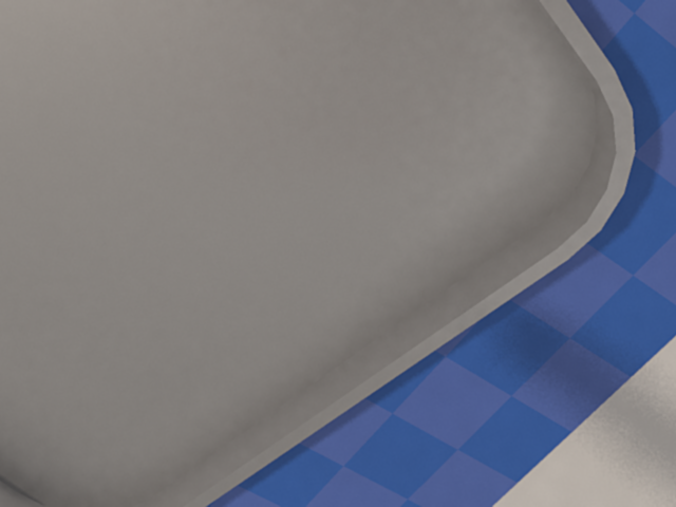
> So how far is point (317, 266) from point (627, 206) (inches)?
4.2 in
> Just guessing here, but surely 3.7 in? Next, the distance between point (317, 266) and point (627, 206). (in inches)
4.2 in
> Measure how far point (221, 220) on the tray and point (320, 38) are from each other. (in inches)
2.7 in
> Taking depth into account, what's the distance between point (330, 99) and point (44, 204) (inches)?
3.9 in
